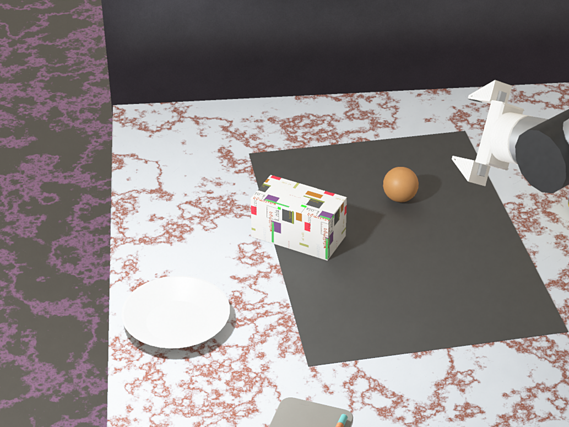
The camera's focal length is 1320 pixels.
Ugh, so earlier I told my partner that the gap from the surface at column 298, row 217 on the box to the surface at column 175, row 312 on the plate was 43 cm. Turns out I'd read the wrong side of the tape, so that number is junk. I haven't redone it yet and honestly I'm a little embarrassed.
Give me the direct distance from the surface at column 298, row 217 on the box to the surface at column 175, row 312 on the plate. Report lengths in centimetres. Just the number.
24
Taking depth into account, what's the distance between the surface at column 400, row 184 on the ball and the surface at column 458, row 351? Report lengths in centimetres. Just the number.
34
